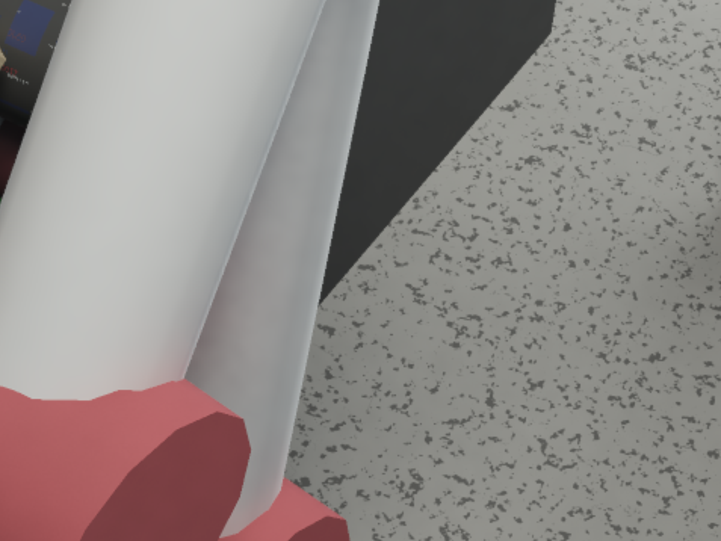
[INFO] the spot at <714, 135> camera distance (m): 1.242
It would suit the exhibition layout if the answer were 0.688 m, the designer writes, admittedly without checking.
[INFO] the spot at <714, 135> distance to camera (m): 1.242
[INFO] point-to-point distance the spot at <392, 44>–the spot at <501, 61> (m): 0.159
